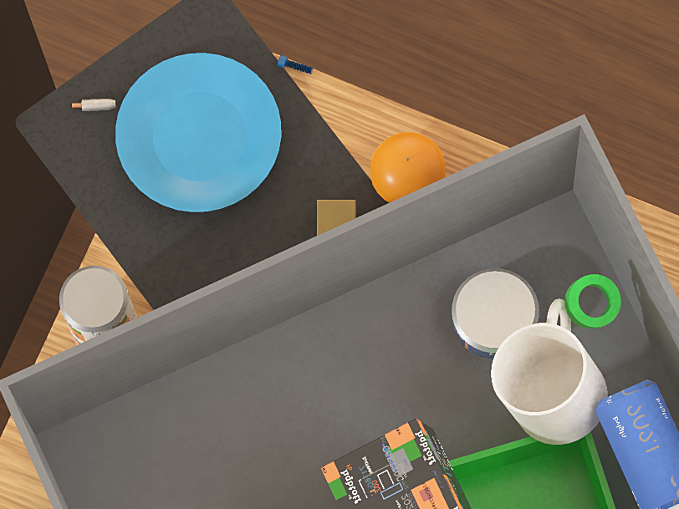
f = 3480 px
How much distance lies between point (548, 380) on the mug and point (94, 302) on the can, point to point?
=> I get 44 centimetres.
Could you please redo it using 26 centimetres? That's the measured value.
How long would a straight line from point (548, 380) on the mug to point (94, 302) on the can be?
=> It's 26 centimetres, as stated.
